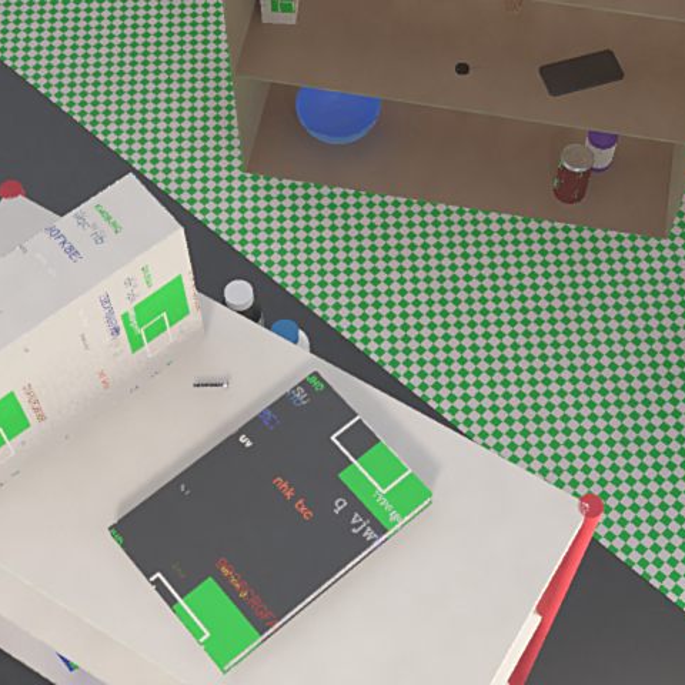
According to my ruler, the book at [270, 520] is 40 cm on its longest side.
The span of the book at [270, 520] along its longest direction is 40 cm.
